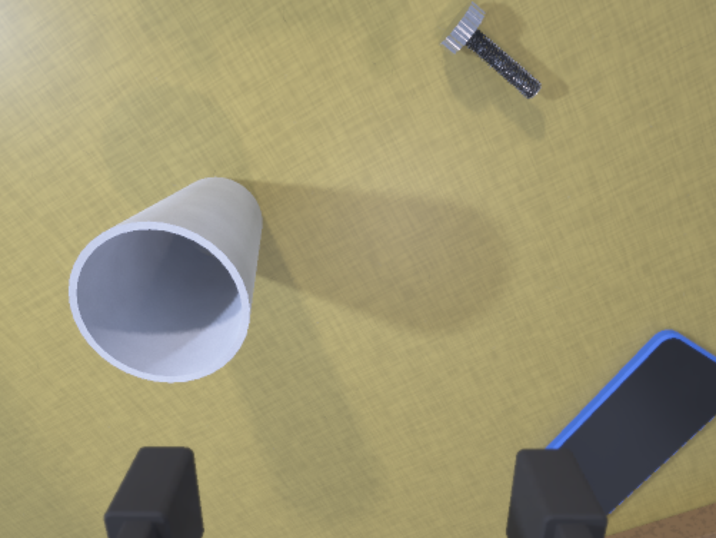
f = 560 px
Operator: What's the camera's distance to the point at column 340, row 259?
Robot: 32.9 cm
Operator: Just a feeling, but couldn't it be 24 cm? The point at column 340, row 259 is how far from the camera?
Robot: 32.9 cm
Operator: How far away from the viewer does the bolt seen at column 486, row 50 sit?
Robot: 27.1 cm
